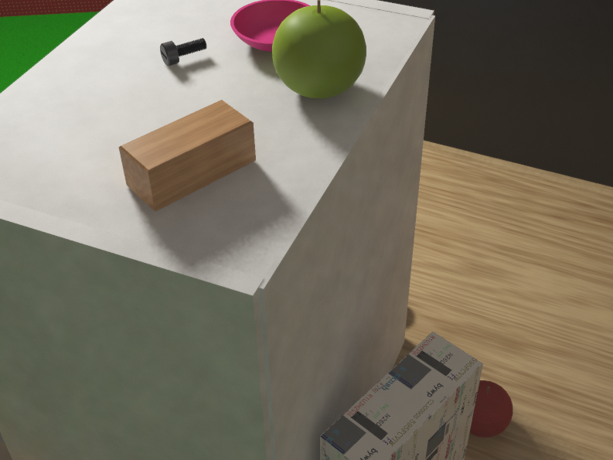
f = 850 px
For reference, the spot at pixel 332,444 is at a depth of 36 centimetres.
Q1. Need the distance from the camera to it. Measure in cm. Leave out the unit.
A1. 36

